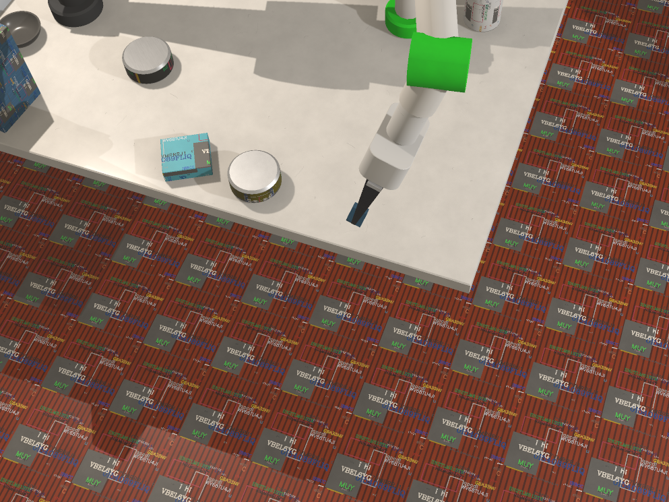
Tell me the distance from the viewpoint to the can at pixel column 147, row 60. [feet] ~5.4 ft
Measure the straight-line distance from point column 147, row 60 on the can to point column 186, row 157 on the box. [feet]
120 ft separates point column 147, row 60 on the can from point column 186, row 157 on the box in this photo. 120 ft can't be right. It looks like about 0.7 ft.
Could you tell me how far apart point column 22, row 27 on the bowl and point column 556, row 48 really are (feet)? ~4.4 ft
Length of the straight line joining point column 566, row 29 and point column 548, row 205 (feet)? ~1.8 ft
